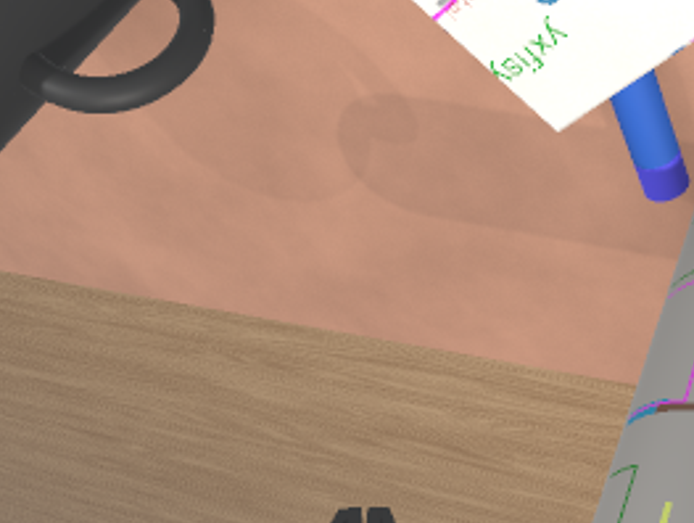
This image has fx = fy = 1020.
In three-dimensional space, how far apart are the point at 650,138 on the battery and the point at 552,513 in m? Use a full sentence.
The Euclidean distance from the point at 650,138 on the battery to the point at 552,513 measures 2.045 meters.
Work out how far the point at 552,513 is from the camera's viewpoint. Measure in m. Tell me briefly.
The depth at the point at 552,513 is 2.208 meters.
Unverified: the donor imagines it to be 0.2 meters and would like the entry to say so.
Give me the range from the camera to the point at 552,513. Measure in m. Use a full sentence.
Seen from the camera, the point at 552,513 lies at a depth of 2.208 meters.
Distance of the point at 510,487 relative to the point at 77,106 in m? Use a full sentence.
A string stretched from the point at 77,106 to the point at 510,487 would measure 2.036 meters.
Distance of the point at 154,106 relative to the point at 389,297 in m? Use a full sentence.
A straight line from the point at 389,297 to the point at 154,106 would be 0.121 meters long.
